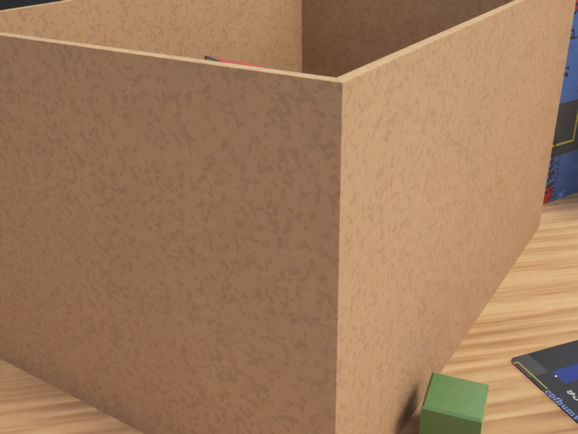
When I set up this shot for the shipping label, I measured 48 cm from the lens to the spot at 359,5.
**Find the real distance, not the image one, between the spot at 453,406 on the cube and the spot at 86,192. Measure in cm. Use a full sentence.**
The spot at 453,406 on the cube and the spot at 86,192 are 16.9 cm apart.

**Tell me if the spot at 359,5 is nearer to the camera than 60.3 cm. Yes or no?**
yes

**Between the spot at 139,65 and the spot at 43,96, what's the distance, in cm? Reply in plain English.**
Straight-line distance, the spot at 139,65 to the spot at 43,96: 5.4 cm.

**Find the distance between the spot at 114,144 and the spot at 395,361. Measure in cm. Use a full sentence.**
Measured in 3D, the distance from the spot at 114,144 to the spot at 395,361 is 13.6 cm.

